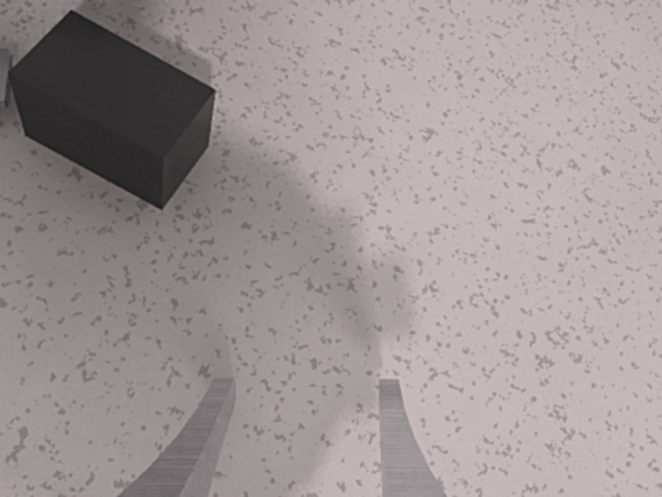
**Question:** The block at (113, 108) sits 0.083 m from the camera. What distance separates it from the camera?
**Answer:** 0.083 m

